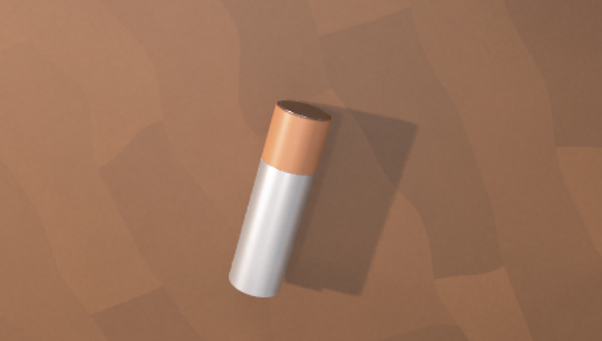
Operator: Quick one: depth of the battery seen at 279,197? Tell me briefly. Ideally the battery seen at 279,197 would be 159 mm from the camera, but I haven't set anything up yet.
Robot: I'd say 177 mm.
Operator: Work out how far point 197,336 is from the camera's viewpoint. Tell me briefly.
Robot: 207 mm.
